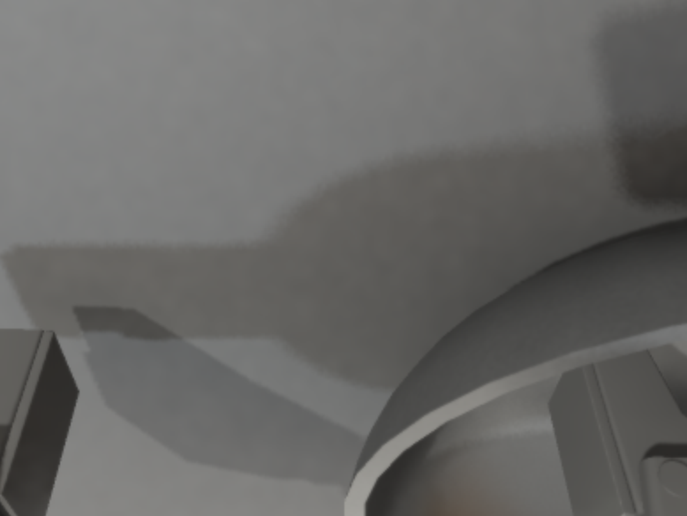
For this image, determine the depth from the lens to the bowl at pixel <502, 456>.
148 mm.
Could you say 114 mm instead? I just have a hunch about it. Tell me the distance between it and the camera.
148 mm.
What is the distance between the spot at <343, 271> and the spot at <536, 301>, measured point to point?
37 mm.
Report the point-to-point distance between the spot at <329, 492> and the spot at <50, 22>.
140 mm.
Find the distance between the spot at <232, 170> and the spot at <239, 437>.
83 mm.
